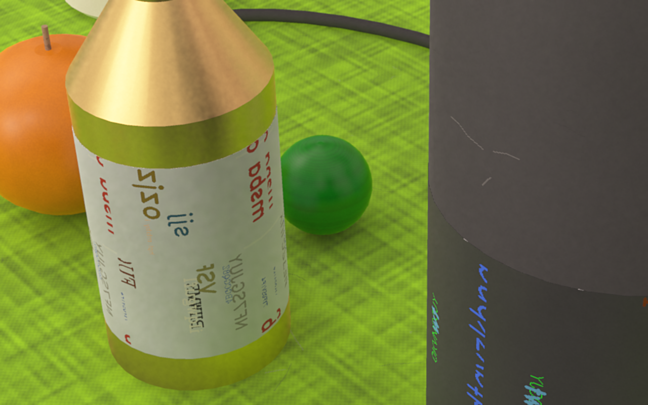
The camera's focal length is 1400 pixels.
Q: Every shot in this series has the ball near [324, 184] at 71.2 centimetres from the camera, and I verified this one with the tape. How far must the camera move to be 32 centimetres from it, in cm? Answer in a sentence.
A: It works out to 39.2 centimetres.
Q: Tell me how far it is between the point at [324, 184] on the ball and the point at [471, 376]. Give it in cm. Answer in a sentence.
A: It comes to 29.6 centimetres.
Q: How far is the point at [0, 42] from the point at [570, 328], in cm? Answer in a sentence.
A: It comes to 63.1 centimetres.
